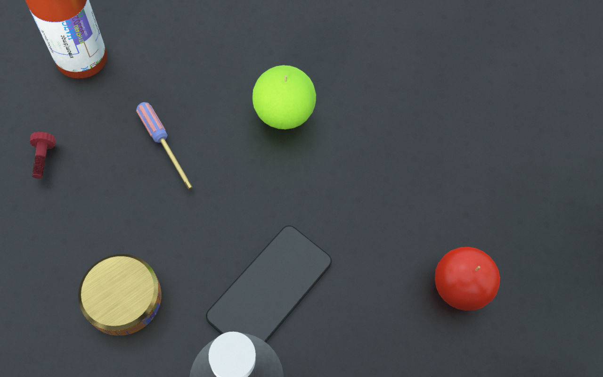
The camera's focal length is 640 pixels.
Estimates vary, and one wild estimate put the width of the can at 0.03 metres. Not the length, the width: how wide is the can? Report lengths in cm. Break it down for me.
Distance from the camera ≈ 68.9 cm
Opposite edges: (91, 323), (149, 265)
Apparent size = sqrt((149 - 91)^2 + (323 - 265)^2) = 82 px
Real size = distance from the camera * apparent size / focal length = 68.9 * 82 / 640 = 8.8 cm
